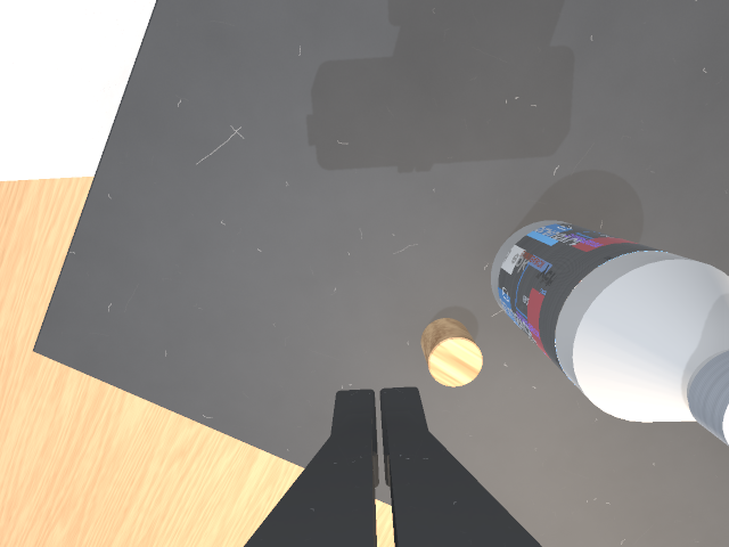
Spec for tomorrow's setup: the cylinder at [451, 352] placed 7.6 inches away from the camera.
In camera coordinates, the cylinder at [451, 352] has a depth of 9.6 inches.
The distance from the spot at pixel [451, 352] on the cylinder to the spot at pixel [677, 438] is 7.8 inches.
